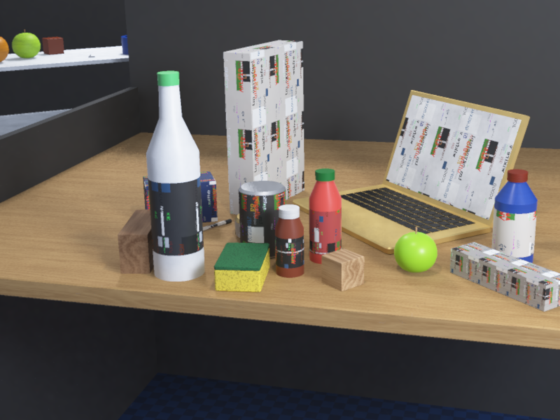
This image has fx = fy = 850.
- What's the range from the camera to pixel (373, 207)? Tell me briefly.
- That's 1.537 meters.
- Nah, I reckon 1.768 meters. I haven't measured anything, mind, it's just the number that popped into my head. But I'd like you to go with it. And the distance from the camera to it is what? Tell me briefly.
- Somewhere near 1.537 meters.
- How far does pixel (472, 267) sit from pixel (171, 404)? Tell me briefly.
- About 1.299 meters, straight-line.
